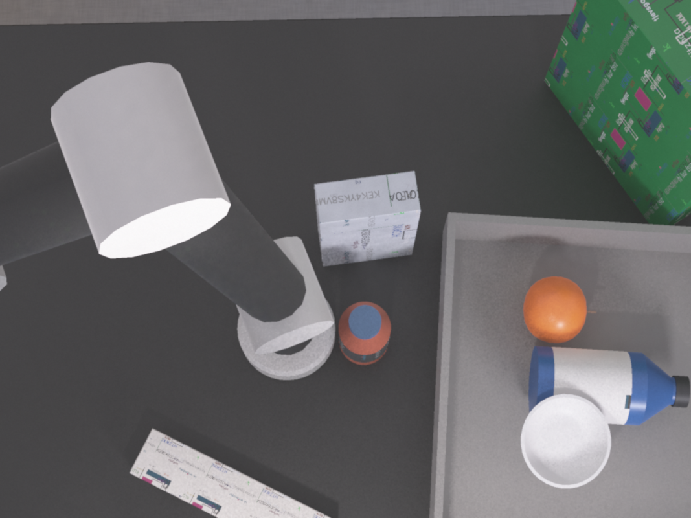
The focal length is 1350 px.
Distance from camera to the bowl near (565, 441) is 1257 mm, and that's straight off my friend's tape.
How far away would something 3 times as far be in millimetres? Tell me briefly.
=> That would be 3771 mm.
